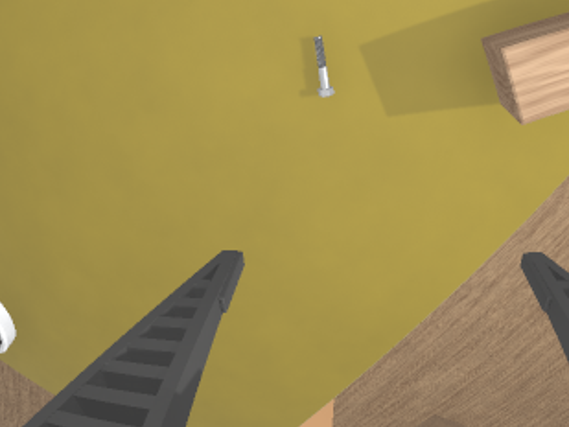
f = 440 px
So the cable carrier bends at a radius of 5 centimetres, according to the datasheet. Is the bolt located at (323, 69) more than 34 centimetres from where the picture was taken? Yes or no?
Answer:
No
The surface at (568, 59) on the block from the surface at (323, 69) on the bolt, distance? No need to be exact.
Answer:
Approximately 13 centimetres
